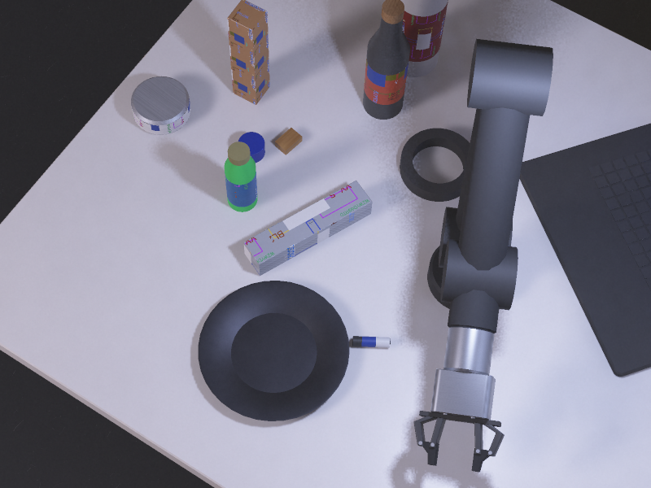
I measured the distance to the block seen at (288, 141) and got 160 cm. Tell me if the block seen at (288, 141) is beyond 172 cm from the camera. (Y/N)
N

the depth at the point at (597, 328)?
Approximately 149 cm

